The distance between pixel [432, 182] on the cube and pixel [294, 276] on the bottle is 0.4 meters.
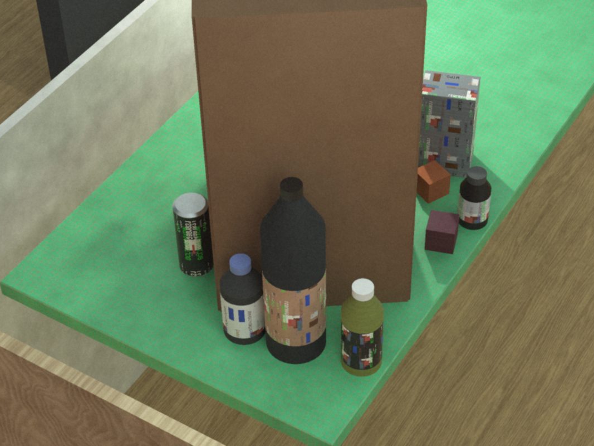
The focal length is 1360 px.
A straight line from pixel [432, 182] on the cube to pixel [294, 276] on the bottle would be 0.4 meters long.
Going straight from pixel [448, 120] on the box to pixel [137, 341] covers 0.6 meters.
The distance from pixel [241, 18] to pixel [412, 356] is 1.2 meters.
